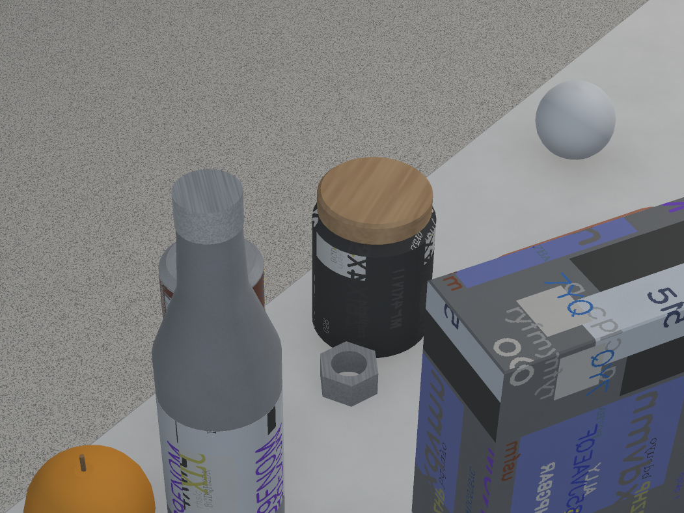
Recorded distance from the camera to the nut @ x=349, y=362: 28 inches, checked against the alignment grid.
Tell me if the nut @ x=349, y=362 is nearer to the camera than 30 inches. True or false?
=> true
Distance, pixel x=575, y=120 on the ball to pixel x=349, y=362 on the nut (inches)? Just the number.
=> 8.4
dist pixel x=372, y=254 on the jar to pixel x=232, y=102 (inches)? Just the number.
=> 45.1
